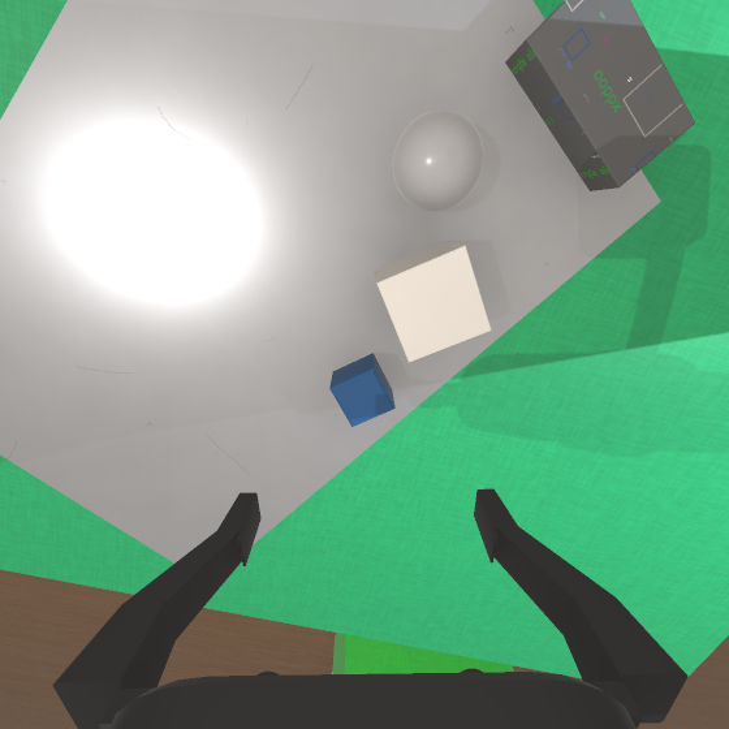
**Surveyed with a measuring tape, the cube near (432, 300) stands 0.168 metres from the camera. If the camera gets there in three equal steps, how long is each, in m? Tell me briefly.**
That comes to 0.056 metres.

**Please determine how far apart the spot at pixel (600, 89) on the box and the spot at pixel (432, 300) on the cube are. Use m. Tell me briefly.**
I get 0.108 metres.

